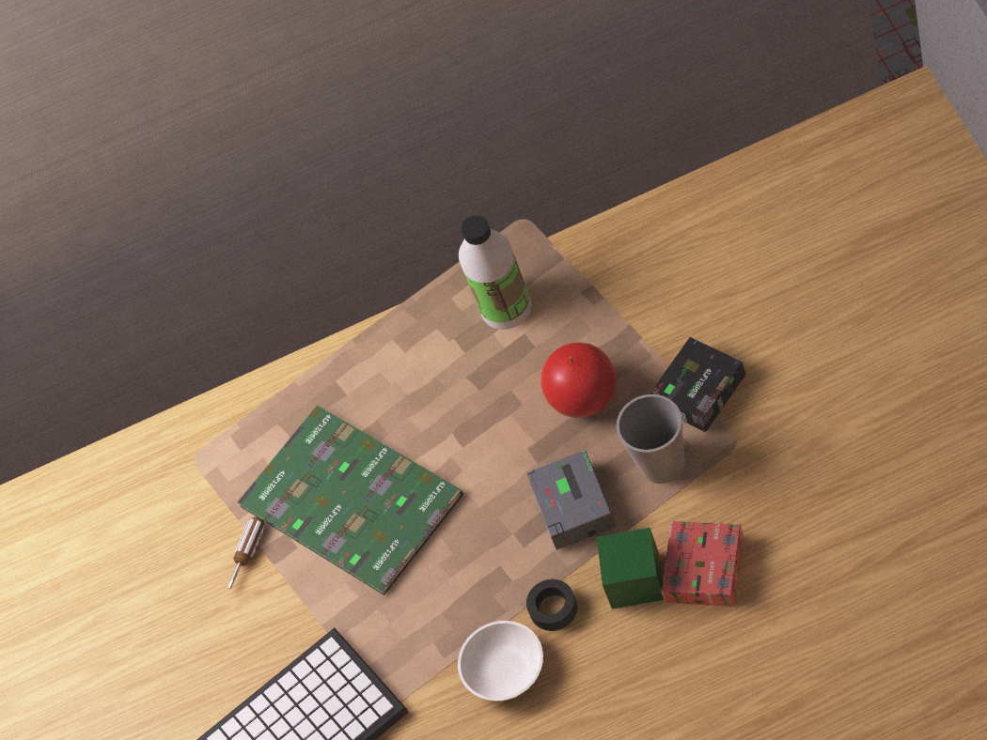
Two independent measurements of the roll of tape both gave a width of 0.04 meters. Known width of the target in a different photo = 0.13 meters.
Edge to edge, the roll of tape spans 0.04 meters.
